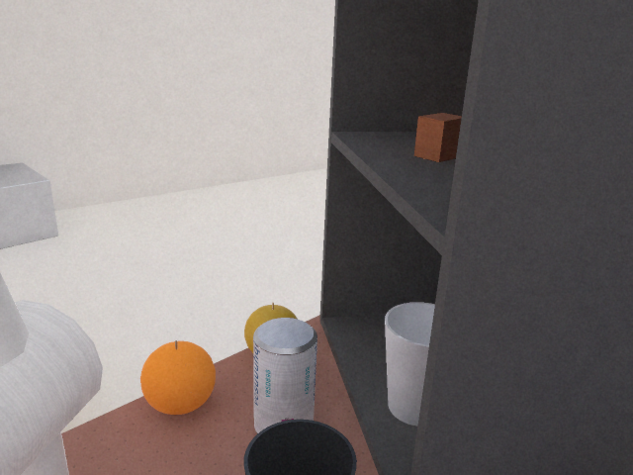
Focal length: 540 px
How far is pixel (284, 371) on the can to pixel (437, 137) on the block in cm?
28.4 centimeters

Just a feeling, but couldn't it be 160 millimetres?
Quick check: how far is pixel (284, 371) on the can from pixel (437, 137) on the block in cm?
28.4 centimeters

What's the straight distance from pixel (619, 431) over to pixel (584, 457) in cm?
3.7 centimeters

